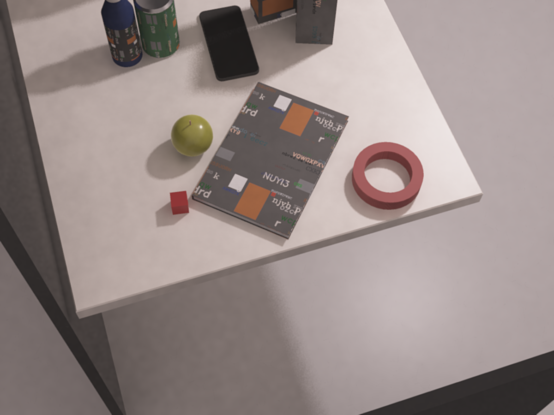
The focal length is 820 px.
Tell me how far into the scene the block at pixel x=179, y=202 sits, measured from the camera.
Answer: Approximately 1.25 m.
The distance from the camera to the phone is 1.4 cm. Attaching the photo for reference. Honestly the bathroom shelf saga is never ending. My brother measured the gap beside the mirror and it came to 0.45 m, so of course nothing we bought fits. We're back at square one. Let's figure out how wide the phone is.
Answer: Just about 0.08 m.
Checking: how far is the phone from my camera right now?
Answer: It looks closer to 1.43 m, so I'd double-check that 1.4 cm.
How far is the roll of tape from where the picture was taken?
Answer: Somewhere near 1.31 m.
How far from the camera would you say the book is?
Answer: Its depth is about 1.31 m.
